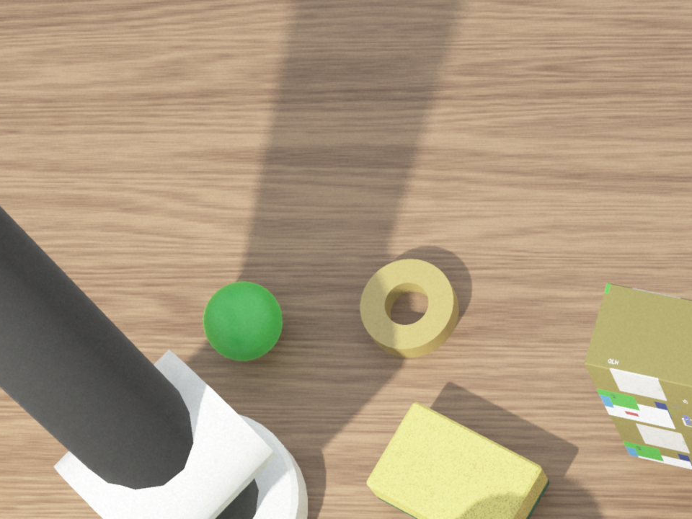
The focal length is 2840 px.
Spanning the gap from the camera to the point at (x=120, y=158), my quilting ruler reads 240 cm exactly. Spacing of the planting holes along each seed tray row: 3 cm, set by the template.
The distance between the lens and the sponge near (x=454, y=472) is 219 cm.
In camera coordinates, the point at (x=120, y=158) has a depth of 240 cm.
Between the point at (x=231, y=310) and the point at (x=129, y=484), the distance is 23 cm.
